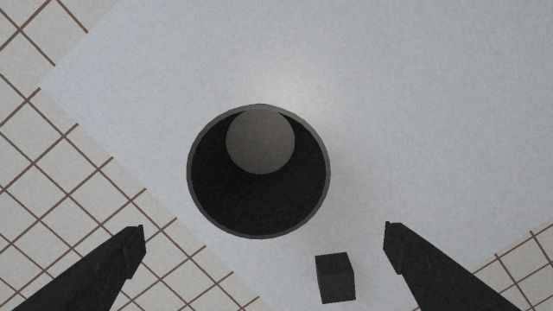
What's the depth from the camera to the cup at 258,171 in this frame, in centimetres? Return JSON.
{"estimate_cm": 30.2}
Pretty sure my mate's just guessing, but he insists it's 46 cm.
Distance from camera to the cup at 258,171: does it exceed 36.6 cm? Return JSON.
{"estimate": false}
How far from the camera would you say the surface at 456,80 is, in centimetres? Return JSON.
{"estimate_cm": 28.7}
